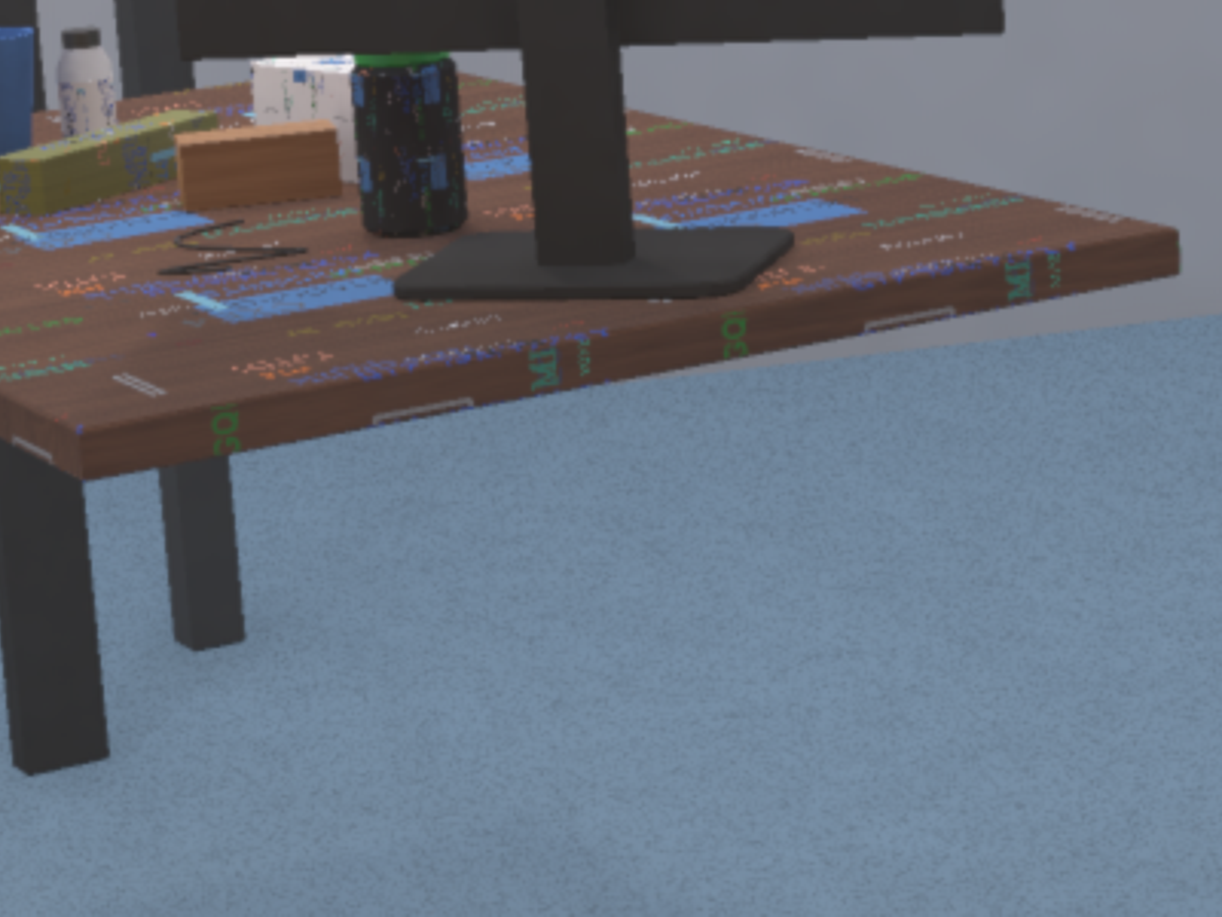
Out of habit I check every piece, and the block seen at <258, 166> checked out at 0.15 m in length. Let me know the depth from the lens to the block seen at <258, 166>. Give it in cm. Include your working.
Physical size = 15.0 cm, as given
Opposite edges: (177, 173), (338, 156)
Size in the image = sqrt((338 - 177)**2 + (173 - 156)**2) = 162 px
Focal length ~ 4070 px
Distance = focal length * physical size / size in the image = 4070 * 15.0 / 162 = 376.9 cm
